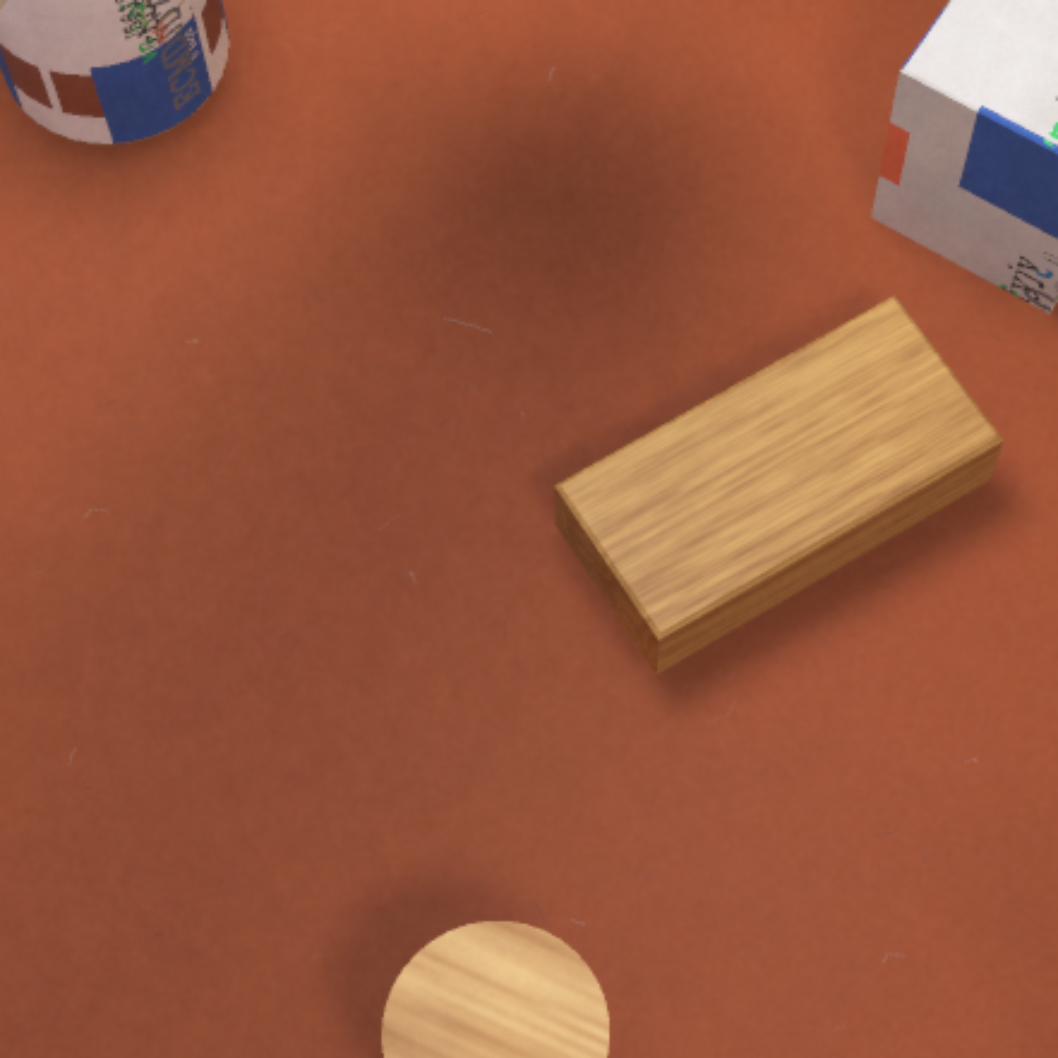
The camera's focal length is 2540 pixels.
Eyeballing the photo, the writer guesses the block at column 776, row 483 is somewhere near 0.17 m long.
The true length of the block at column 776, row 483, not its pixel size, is 0.12 m.
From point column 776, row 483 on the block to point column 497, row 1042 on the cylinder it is 0.19 m.
